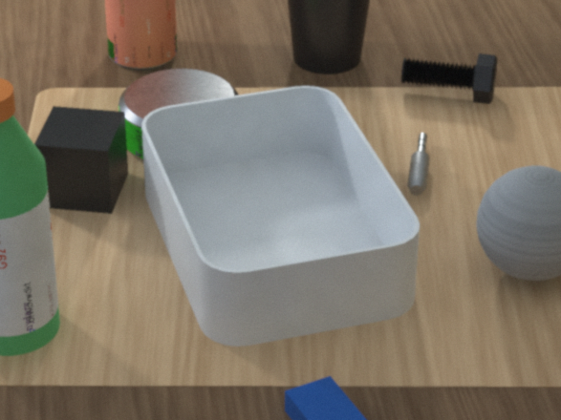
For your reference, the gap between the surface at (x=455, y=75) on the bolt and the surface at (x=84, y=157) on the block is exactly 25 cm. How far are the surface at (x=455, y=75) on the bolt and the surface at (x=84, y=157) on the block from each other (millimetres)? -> 250
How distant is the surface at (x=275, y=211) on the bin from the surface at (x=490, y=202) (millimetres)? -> 131
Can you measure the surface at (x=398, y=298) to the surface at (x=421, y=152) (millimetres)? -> 142
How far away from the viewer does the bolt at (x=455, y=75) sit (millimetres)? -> 1010
